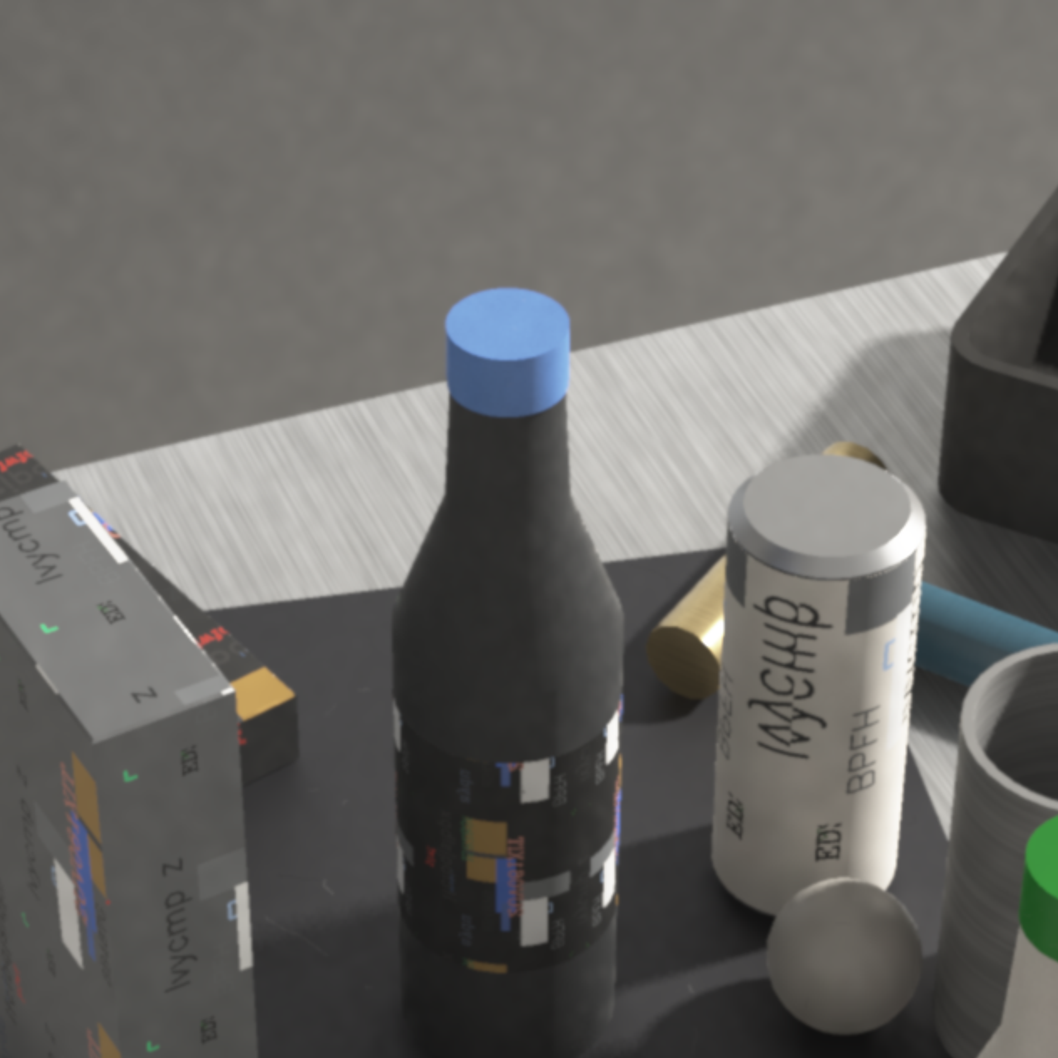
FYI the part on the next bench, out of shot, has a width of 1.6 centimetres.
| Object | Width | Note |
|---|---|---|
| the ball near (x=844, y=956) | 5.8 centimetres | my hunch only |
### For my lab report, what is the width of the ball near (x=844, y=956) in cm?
About 4.2 centimetres

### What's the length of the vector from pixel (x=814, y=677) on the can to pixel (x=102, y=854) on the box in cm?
About 22.9 centimetres

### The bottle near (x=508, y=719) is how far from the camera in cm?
About 96.2 centimetres

